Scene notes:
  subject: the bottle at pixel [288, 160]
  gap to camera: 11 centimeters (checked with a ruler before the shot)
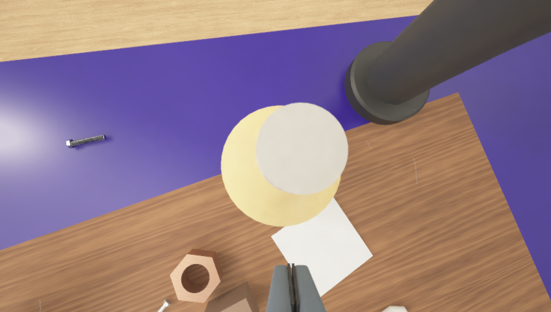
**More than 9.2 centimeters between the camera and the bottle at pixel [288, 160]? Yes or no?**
Yes.

